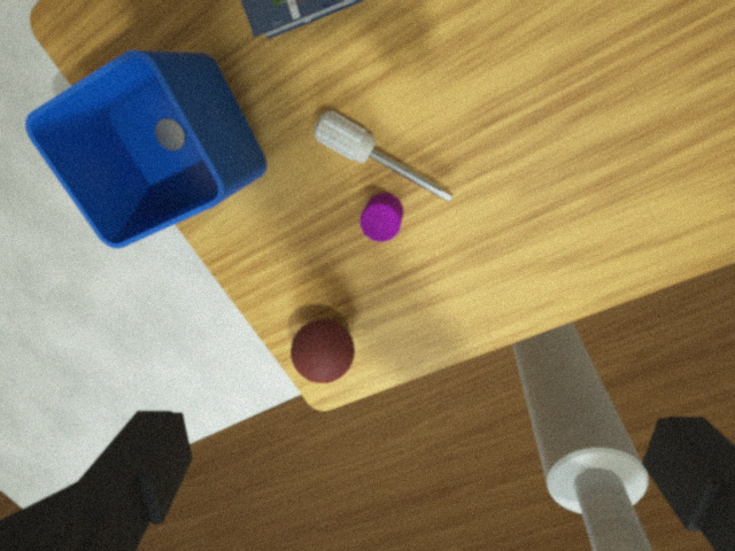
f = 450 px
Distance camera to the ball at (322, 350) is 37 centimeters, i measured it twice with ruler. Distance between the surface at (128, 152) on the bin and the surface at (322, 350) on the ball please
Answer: 23 centimeters
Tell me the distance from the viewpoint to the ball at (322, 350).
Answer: 37 centimeters
